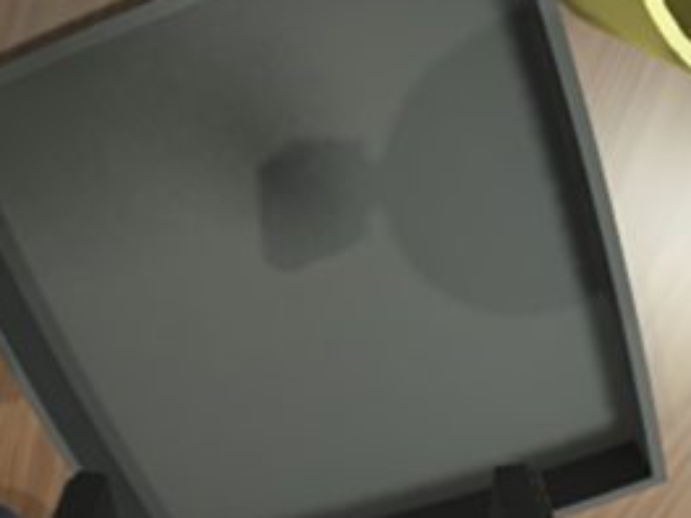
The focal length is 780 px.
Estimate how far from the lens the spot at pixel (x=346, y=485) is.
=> 27.6 centimetres
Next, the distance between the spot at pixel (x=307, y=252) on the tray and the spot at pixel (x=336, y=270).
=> 1.1 centimetres
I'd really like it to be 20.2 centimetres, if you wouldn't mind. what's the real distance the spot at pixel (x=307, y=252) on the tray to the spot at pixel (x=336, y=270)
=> 1.1 centimetres
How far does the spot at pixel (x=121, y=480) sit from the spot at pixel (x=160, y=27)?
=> 16.4 centimetres
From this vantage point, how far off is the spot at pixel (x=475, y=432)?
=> 26.6 centimetres
